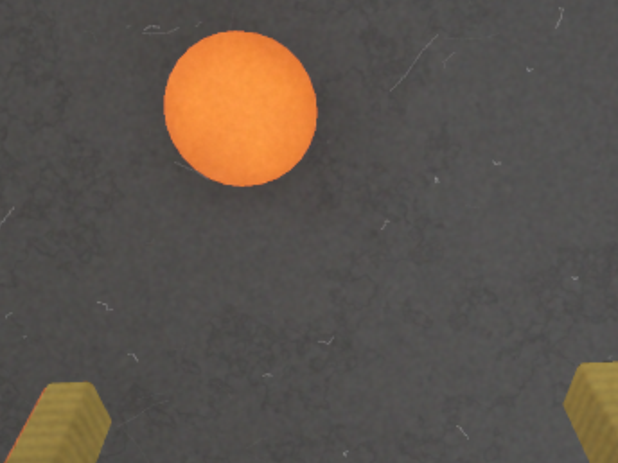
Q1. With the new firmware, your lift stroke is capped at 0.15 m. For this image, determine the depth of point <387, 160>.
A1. Its depth is about 0.214 m.

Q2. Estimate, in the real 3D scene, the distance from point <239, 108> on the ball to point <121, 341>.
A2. approx 0.136 m

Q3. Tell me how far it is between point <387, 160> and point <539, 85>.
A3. Around 0.071 m.

